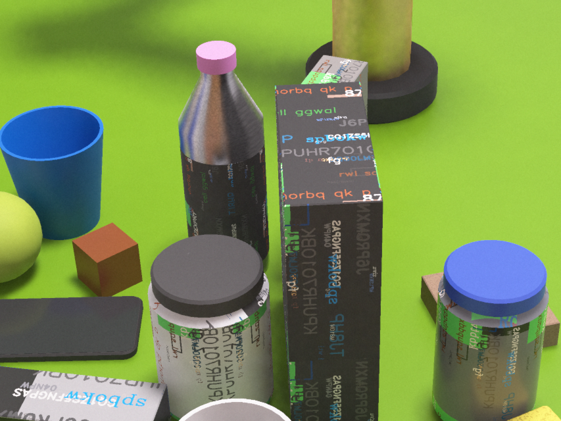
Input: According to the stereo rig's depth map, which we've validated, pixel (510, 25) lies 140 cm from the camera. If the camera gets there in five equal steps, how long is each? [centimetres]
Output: 28 cm
